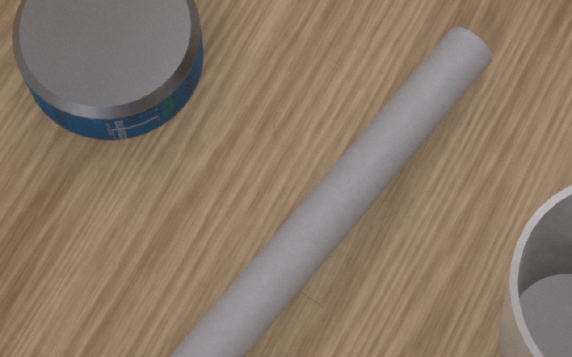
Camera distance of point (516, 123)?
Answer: Close to 0.545 meters.
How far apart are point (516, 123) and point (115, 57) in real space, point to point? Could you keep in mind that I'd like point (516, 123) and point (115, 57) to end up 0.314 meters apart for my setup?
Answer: Around 0.189 meters, point to point.
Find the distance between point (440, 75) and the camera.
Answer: Estimated at 0.524 meters.
